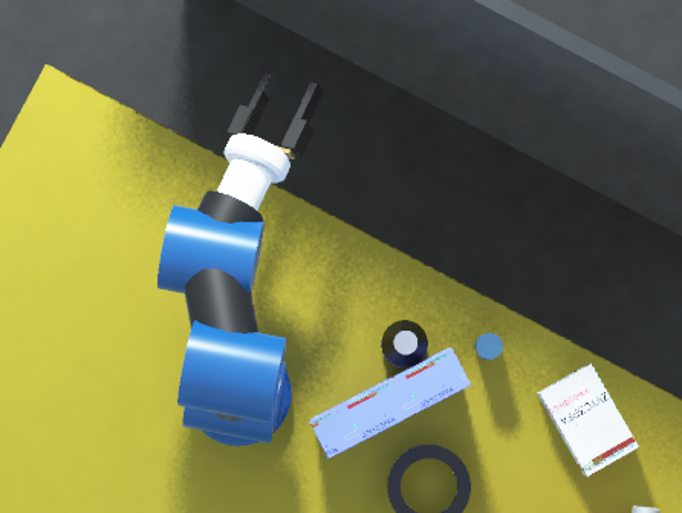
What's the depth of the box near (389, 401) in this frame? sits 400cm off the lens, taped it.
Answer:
The box near (389, 401) sits 400cm from the camera.
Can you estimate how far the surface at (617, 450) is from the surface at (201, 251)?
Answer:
From the surface at (201, 251) to the surface at (617, 450) it is 82cm.
